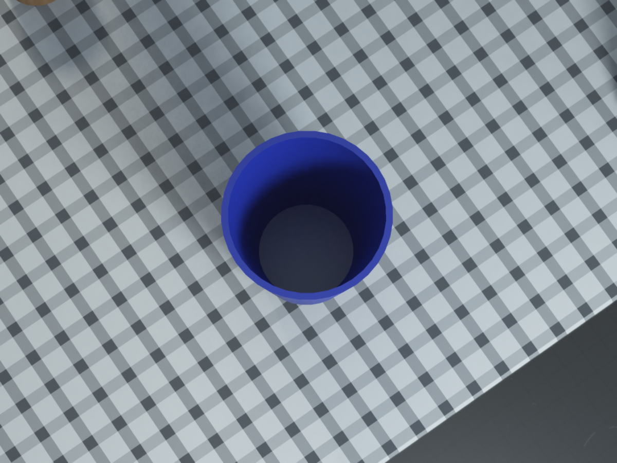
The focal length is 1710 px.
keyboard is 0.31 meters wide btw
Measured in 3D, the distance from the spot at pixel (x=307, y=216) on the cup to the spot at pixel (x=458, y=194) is 0.08 meters.
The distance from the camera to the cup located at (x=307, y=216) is 0.85 meters.
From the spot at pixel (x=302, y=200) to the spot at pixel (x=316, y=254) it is 0.03 meters.
